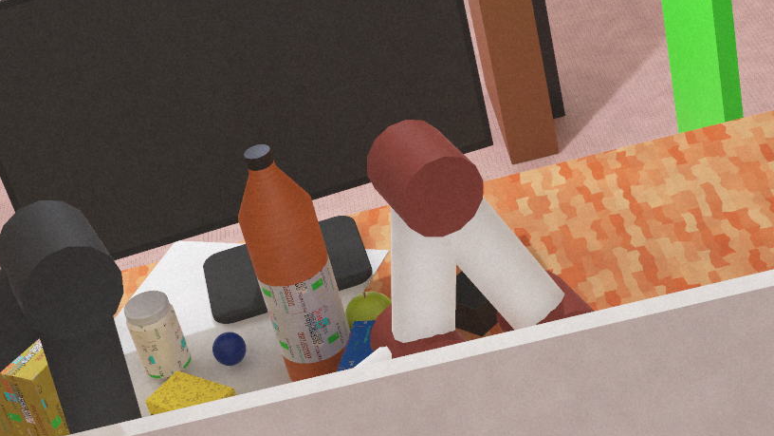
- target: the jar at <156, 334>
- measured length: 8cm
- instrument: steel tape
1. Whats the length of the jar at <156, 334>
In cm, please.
8cm
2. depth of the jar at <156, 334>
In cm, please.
139cm
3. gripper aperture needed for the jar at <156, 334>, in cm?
4cm
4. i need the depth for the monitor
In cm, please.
139cm
